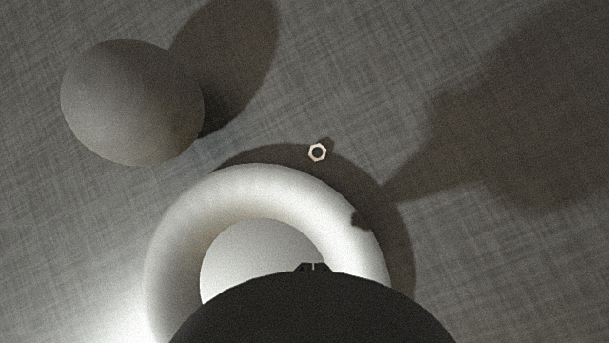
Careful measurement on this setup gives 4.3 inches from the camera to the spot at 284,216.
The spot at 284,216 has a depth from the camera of 4.3 inches.
